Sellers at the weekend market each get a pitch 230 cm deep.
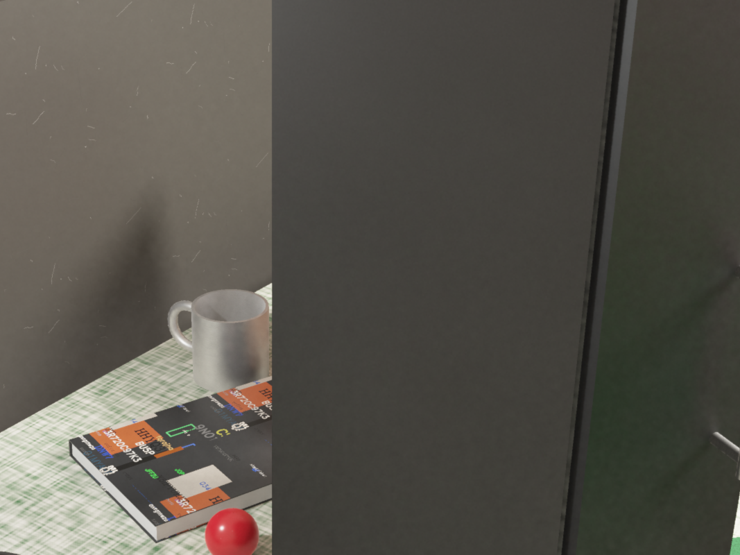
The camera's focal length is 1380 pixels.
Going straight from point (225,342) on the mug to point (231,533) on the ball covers 28 cm.
